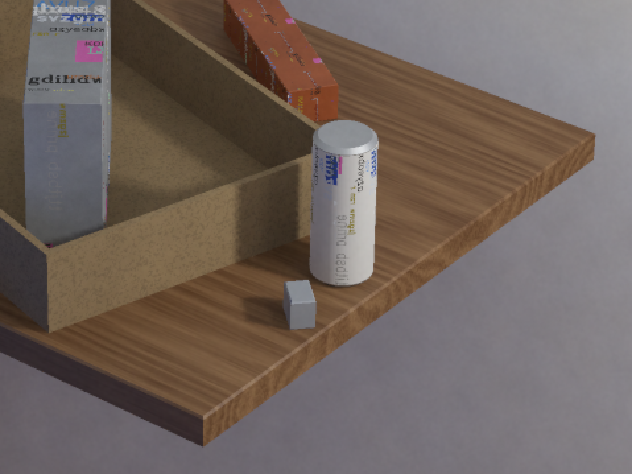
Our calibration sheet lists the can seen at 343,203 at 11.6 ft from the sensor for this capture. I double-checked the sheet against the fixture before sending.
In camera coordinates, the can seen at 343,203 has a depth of 11.6 ft.
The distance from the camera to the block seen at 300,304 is 11.5 ft.
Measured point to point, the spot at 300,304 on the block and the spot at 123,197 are 1 ft apart.
